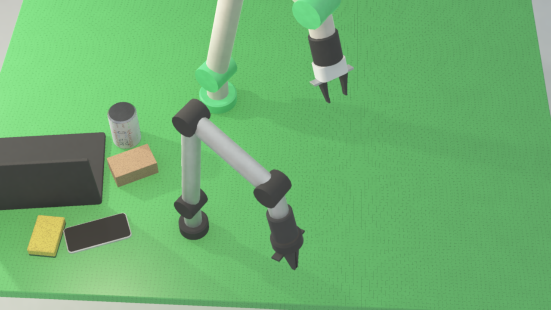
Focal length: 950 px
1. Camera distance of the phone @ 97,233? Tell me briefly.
Estimated at 2.3 m.
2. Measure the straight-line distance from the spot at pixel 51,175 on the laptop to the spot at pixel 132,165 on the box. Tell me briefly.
Approximately 0.23 m.
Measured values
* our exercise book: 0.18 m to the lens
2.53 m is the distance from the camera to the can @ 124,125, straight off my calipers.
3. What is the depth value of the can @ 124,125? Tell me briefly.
2.53 m.
